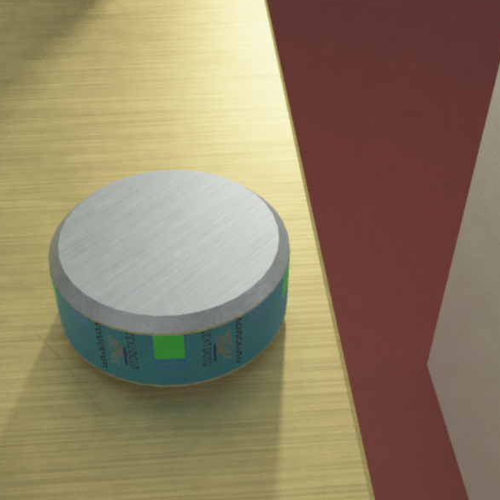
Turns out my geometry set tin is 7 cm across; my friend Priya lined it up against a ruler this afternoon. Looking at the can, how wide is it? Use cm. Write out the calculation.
Depth ≈ 27.9 cm
Endpoints: (51, 278), (288, 278)
Size in the image = 288 − 51 = 237 px
Focal length ≈ 820 px
Physical size = depth × size in the image ÷ focal length = 27.9 × 237 ÷ 820 = 8.1 cm
